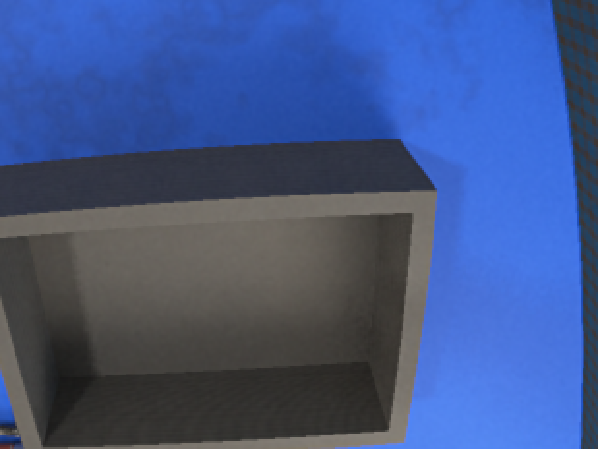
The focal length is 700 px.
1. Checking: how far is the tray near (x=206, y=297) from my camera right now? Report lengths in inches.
11.5 inches
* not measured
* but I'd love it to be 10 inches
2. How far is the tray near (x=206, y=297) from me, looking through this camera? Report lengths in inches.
11.5 inches
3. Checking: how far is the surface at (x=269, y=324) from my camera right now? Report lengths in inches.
11.9 inches
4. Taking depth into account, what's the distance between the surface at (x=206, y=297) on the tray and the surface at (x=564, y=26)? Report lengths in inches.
21.7 inches
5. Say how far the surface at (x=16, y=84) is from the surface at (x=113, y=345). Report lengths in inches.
4.8 inches
